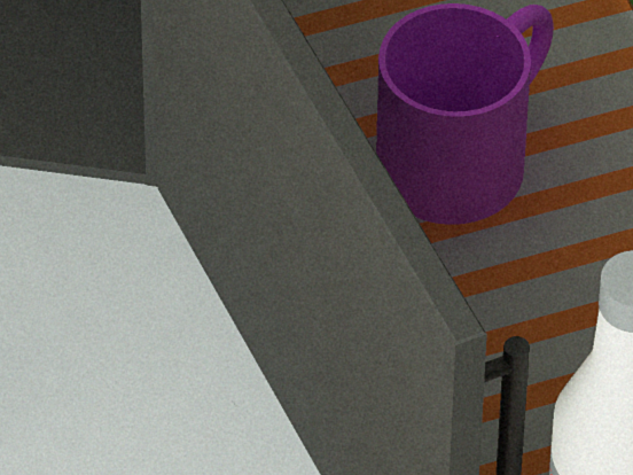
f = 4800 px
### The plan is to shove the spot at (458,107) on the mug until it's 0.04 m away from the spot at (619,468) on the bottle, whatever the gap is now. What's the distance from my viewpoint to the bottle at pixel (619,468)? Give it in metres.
2.02 m.

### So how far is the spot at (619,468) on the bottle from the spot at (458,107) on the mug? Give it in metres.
0.35 m.

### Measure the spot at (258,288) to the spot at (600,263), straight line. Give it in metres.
0.18 m.

